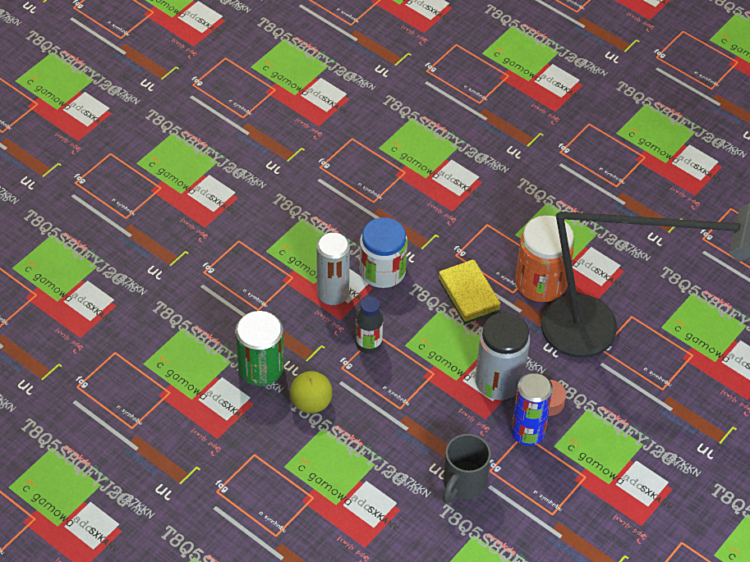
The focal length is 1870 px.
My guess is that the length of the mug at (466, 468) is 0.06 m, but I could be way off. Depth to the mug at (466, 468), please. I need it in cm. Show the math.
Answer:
Physical size ≈ 9.8 cm
Opposite edges: (463, 498), (470, 434)
Apparent size = √((470 - 463)² + (498 - 434)²) = 64 px
Depth = focal length · physical size / apparent size = 1870 · 9.8 / 64 = 286.3 cm
